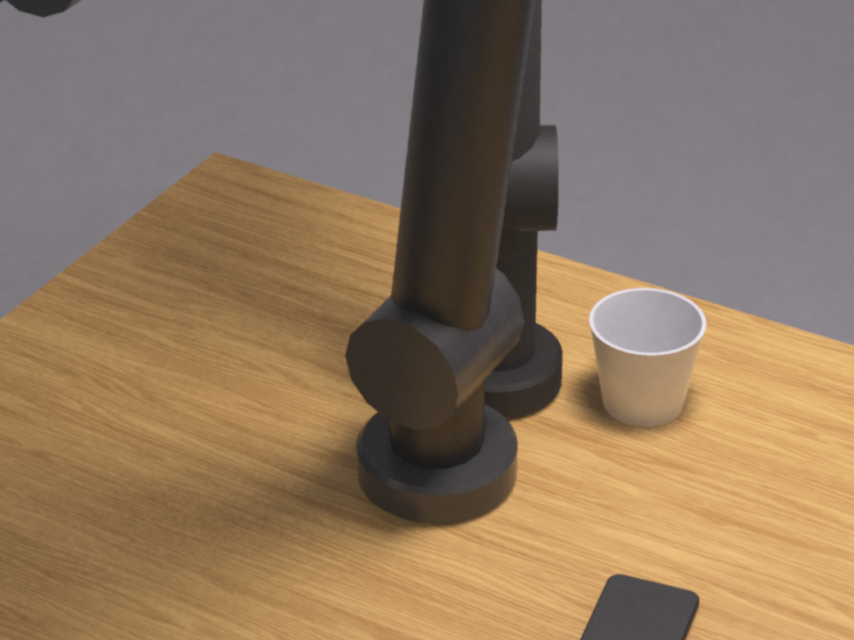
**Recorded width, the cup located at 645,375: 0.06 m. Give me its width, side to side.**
0.06 m

